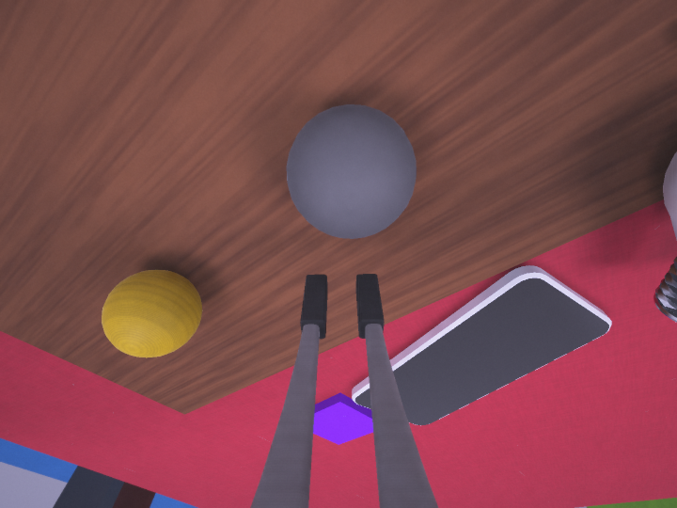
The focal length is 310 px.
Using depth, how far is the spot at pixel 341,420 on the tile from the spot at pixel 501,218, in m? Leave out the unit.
0.191
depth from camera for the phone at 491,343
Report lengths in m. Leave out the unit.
0.173
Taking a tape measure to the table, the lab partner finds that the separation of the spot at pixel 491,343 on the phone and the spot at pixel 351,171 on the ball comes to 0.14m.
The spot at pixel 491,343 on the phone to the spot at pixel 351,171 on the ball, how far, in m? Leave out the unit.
0.14
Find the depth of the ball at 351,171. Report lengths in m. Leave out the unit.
0.077
